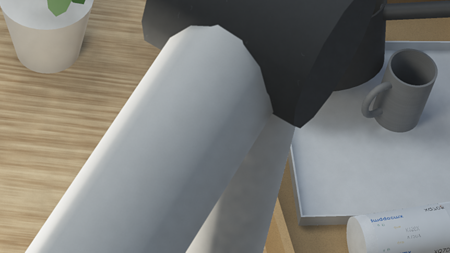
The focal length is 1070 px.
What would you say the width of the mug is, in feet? 0.2 feet wide.
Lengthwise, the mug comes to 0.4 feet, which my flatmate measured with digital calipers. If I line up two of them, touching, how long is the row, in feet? Going by the figure you gave, it's 0.8 feet.
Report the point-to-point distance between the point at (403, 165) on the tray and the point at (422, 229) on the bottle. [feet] Straight line: 0.5 feet.
